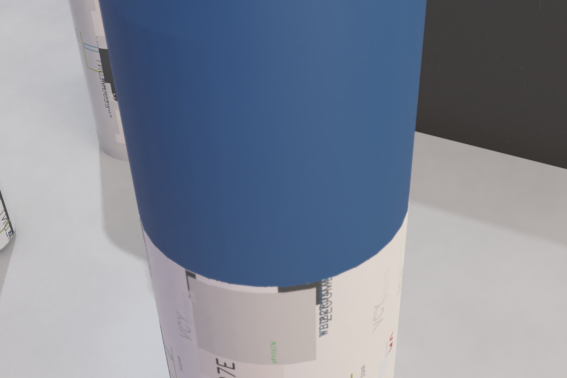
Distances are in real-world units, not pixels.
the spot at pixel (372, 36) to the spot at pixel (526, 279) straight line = 29.1cm
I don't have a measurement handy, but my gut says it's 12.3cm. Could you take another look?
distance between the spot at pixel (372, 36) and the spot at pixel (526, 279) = 29.1cm
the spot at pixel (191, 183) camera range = 20.6cm
